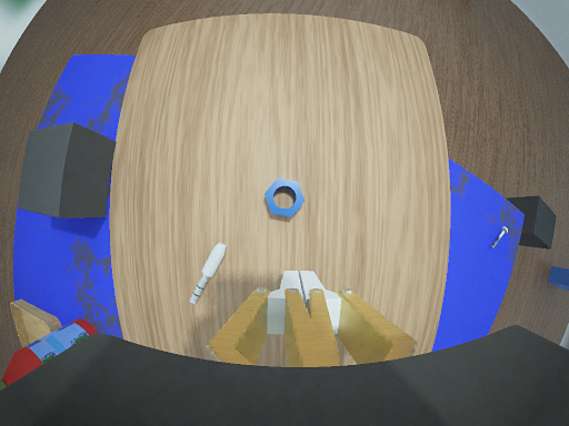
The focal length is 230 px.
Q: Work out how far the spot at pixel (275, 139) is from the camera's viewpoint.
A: The camera sees the spot at pixel (275, 139) at a depth of 7 inches.
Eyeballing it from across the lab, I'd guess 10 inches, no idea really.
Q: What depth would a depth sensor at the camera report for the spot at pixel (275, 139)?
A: In camera coordinates, the spot at pixel (275, 139) has a depth of 7 inches.
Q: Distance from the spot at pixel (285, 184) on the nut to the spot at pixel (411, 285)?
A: From the spot at pixel (285, 184) on the nut to the spot at pixel (411, 285) it is 6 inches.
